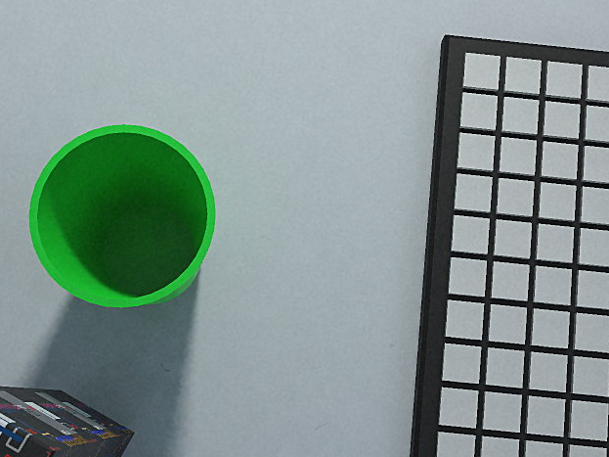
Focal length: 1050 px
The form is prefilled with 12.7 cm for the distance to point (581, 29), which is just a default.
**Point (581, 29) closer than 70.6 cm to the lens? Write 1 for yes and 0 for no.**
1

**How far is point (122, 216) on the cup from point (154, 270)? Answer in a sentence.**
The segment joining point (122, 216) on the cup and point (154, 270) has a length of 2.9 cm.

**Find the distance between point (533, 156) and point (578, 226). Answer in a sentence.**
Point (533, 156) and point (578, 226) are 3.7 cm apart.

